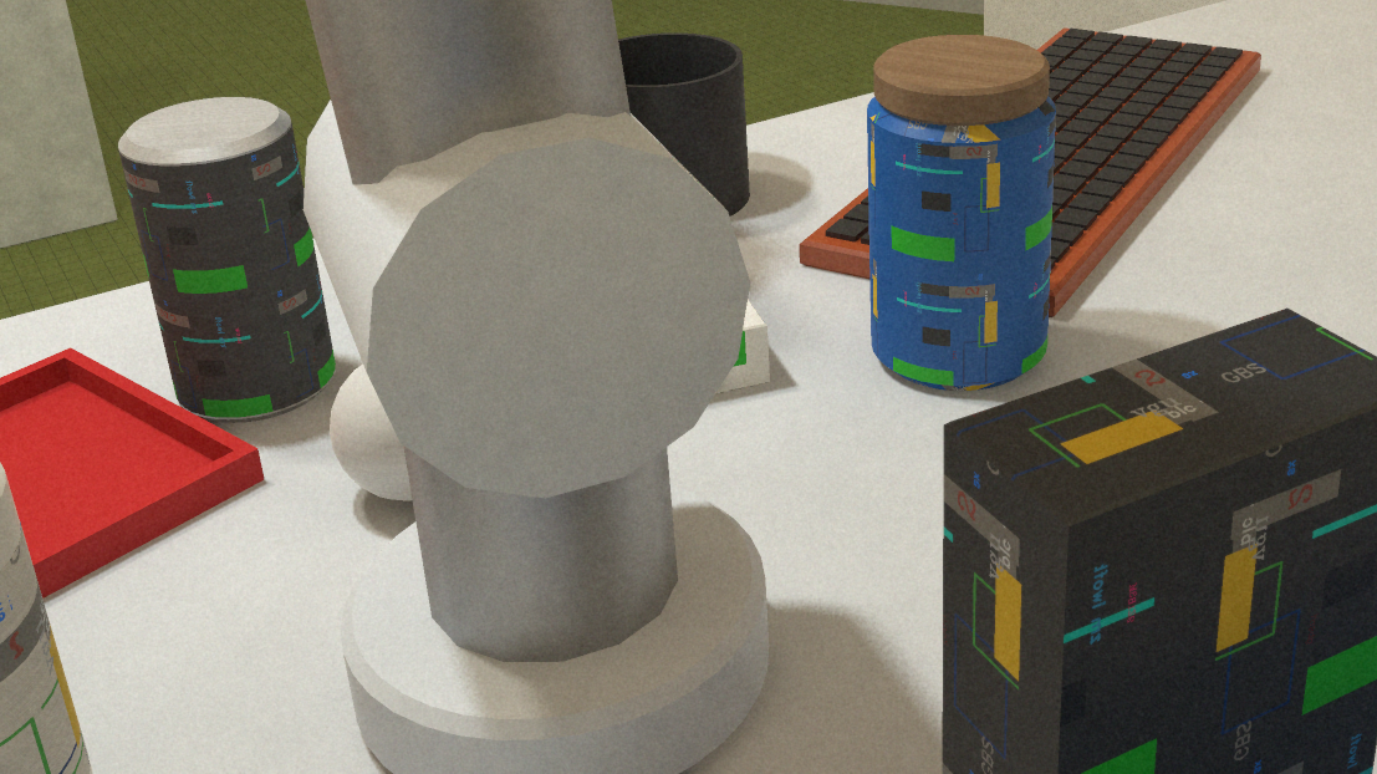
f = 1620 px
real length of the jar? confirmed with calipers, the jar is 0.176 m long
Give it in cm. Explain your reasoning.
True span = 17.6 cm (from the question)
No estimate is needed, so the answer is 17.6 cm.
